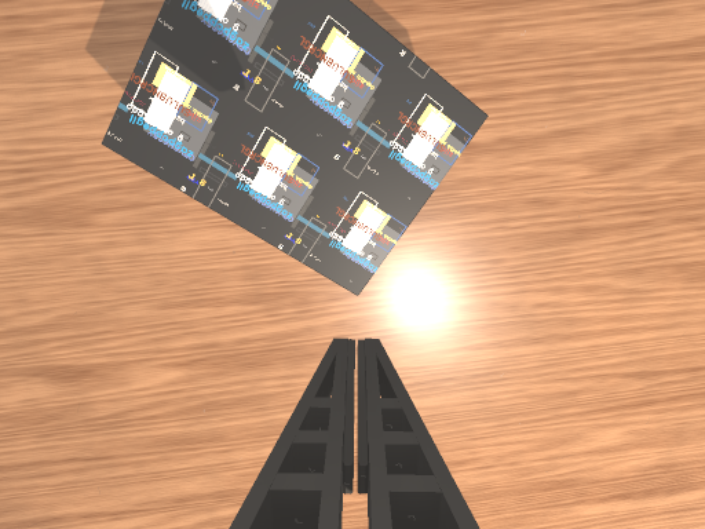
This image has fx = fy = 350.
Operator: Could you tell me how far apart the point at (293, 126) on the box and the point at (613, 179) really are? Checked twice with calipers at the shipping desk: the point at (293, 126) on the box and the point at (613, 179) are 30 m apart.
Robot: About 30 centimetres, going by the photo. Is 30 m a typo?
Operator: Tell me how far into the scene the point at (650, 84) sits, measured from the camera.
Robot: 29 centimetres
